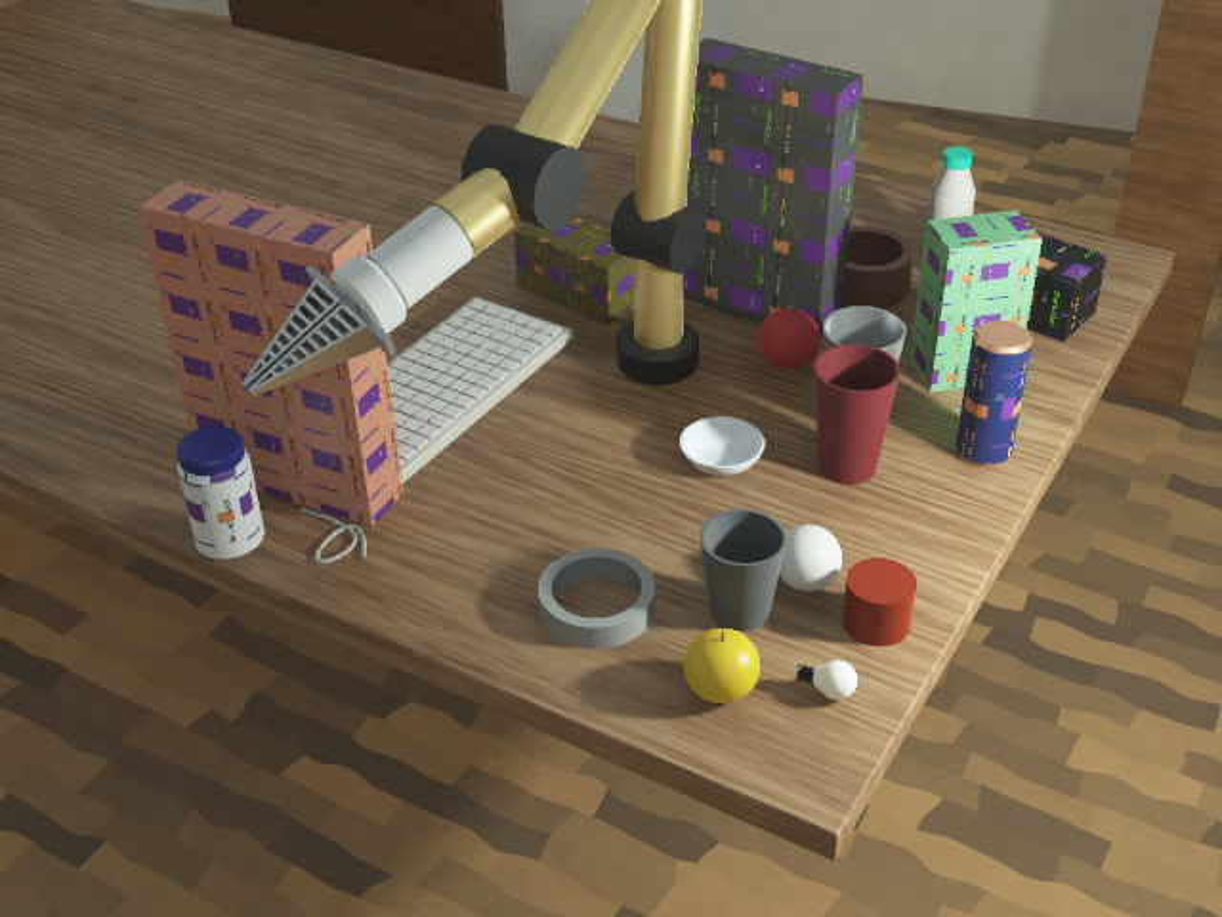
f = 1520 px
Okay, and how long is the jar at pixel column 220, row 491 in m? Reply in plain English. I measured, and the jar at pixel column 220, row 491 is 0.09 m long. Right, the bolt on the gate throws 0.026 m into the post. 0.09 m end to end.
